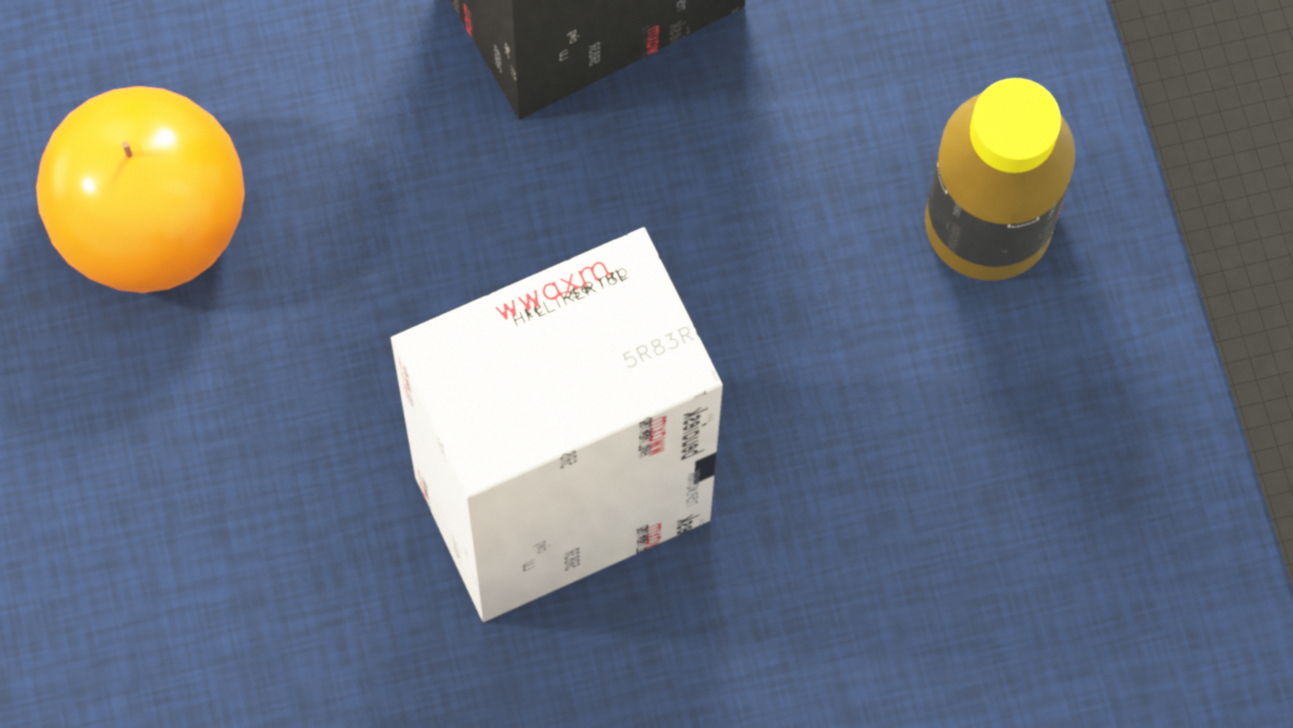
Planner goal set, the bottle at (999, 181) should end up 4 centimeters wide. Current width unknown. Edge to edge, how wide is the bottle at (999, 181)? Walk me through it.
Depth ≈ 130.5 cm
Opposite edges: (936, 162), (1064, 196)
Apparent span = √((1064 − 936)² + (196 − 162)²) = 132 px
Focal length ≈ 3690 px
Physical span = depth × apparent span ÷ focal length = 130.5 × 132 ÷ 3690 = 4.7 cm
